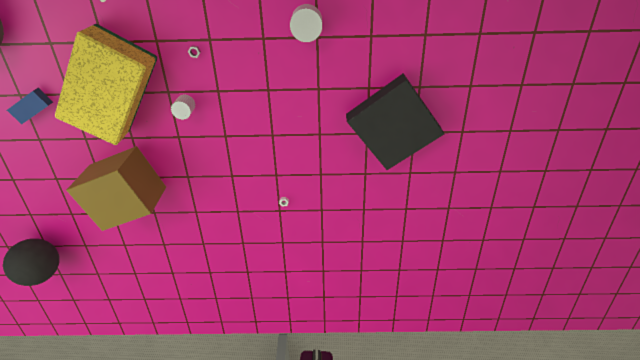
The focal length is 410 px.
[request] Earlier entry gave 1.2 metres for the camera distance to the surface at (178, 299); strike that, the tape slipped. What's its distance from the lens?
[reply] 0.58 metres
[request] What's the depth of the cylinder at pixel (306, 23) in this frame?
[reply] 0.359 metres
